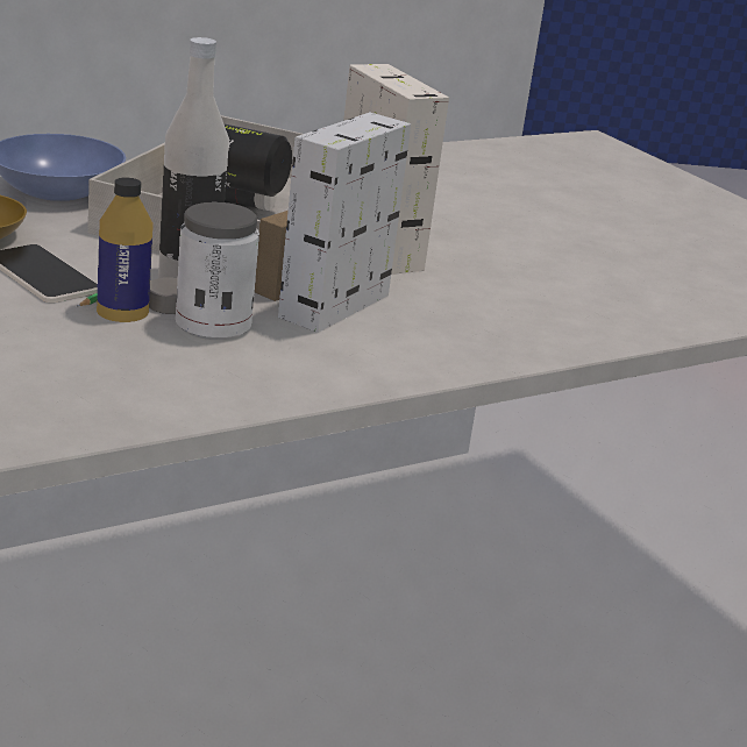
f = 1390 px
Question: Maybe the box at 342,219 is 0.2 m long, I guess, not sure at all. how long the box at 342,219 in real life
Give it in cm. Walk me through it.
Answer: Distance ~ 163.6 cm
Opposite edges: (328, 326), (354, 117)
Size in the image = sqrt((354 - 328)**2 + (326 - 117)**2) = 211 px
True size = distance * size in the image / focal length = 163.6 * 211 / 1390 = 24.8 cm
